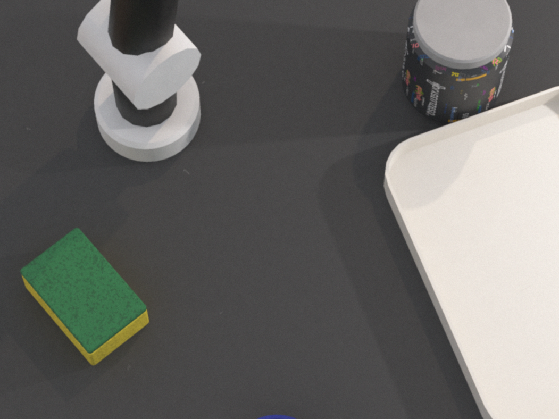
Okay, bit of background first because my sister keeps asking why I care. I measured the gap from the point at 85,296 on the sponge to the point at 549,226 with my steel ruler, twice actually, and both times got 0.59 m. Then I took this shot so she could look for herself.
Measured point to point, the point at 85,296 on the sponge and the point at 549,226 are 0.59 m apart.
